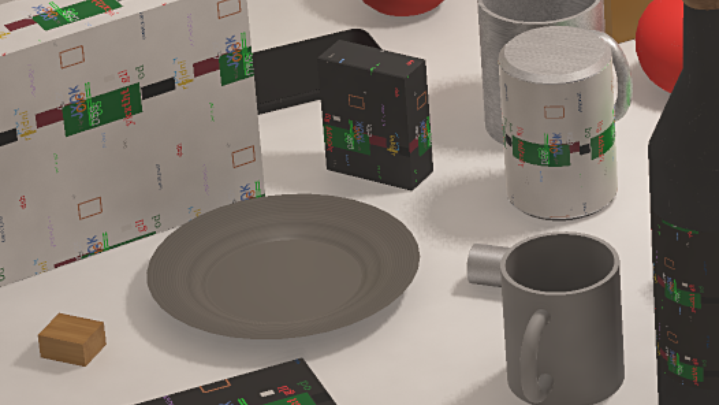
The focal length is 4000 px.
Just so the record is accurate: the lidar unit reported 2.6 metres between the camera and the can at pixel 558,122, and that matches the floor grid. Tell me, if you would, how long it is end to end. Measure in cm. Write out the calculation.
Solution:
Distance from the camera ≈ 260.0 cm (given)
Edge pixels: (553, 26), (562, 219)
Span in the image = sqrt((562 - 553)^2 + (219 - 26)^2) = 193 px
Real span = distance from the camera * span in the image / focal length = 260.0 * 193 / 4000 = 12.5 cm
